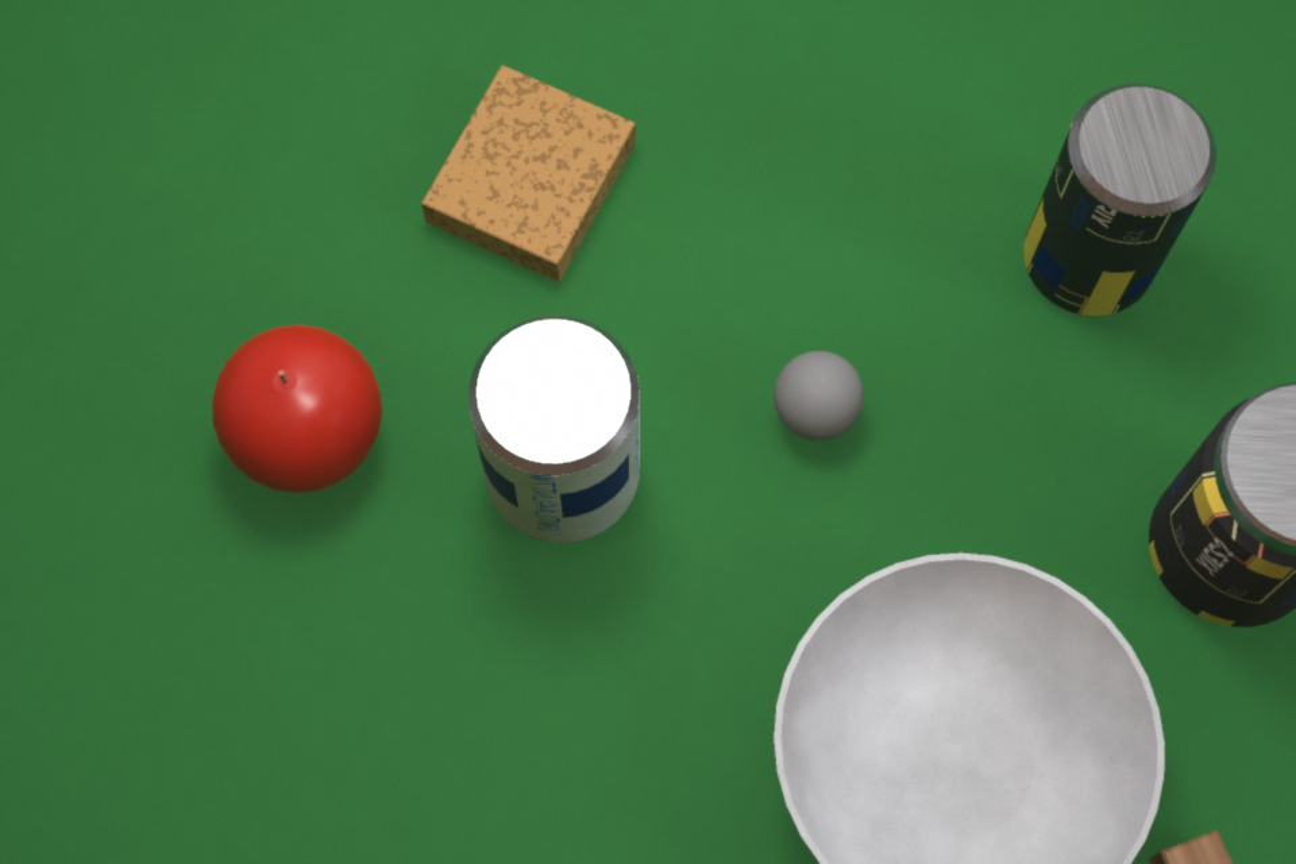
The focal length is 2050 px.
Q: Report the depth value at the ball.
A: 956 mm
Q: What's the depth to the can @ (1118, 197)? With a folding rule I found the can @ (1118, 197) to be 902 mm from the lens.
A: 902 mm
